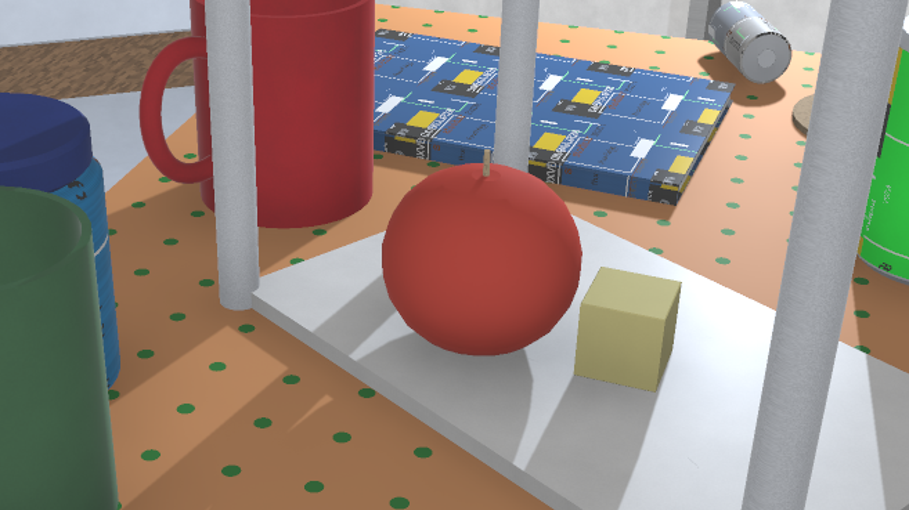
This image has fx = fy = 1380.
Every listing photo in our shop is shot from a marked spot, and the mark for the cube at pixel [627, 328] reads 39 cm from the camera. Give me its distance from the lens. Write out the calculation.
Depth ≈ 39.0 cm (from the question)
So the depth is 39.0 cm.
